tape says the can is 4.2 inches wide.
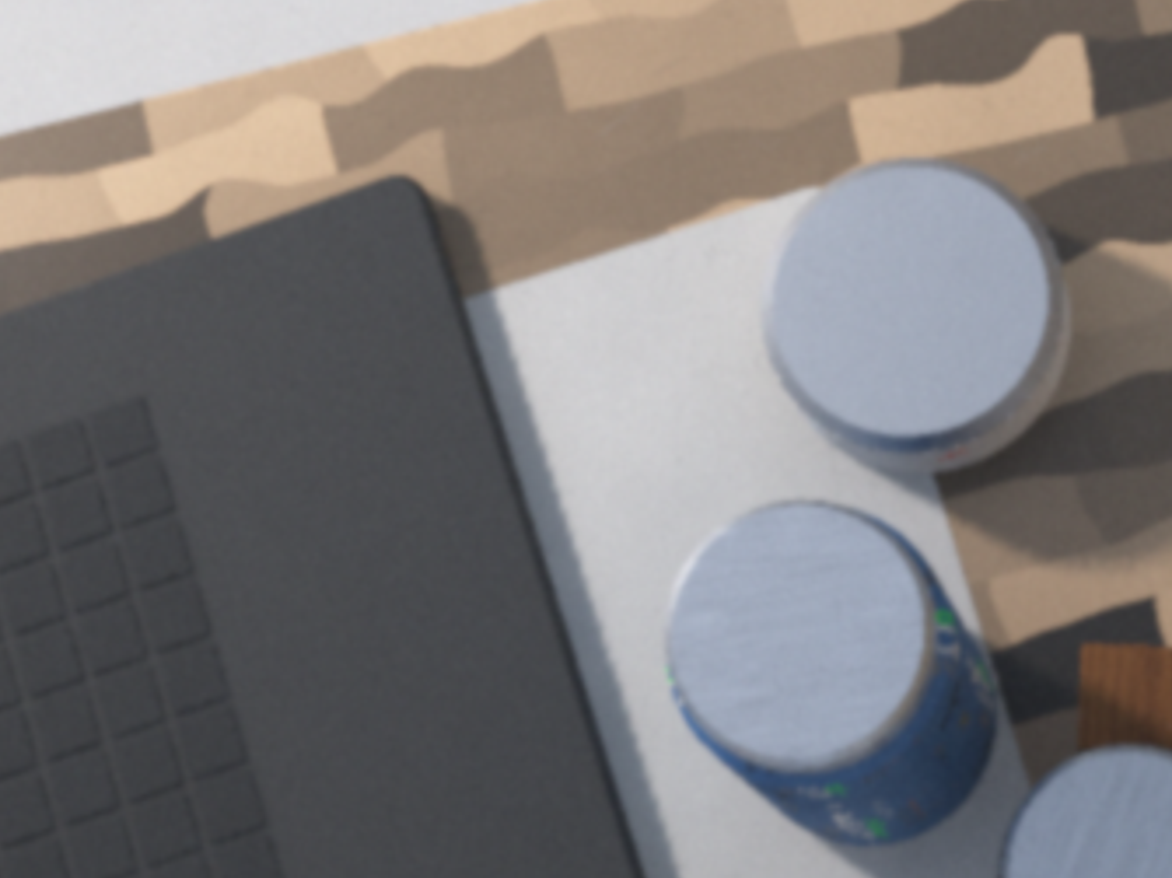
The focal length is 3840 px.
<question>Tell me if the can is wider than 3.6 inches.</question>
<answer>yes</answer>
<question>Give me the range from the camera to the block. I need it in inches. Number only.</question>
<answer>48.9</answer>
